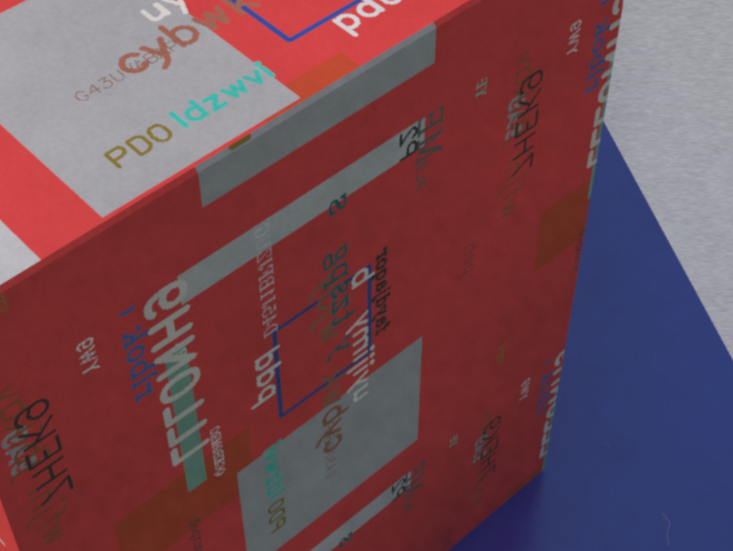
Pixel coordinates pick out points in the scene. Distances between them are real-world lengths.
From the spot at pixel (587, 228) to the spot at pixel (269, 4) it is 10 inches.
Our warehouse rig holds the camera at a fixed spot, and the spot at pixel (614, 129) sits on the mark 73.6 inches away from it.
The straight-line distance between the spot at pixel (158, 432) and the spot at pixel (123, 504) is 0.7 inches.
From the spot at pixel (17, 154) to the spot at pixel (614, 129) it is 67 inches.
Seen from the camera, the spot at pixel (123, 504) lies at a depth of 10.3 inches.
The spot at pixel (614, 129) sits 73.6 inches from the camera.
